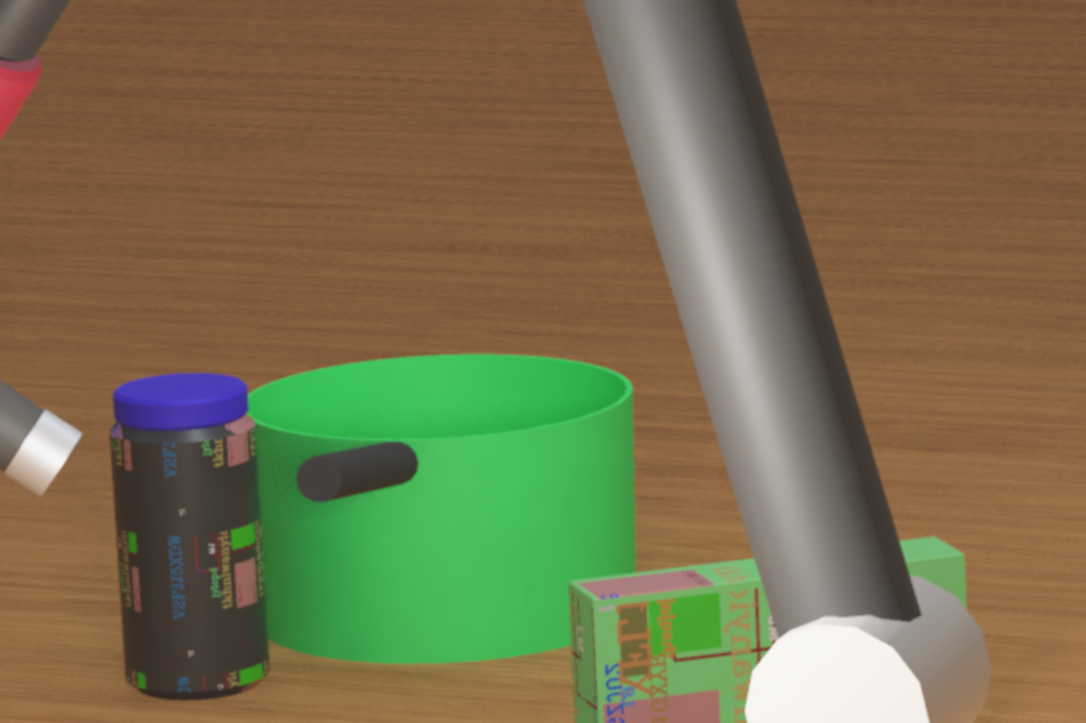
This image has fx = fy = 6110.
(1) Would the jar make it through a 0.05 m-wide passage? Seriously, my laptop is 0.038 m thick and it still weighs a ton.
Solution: No
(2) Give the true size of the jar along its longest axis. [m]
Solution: 0.16 m
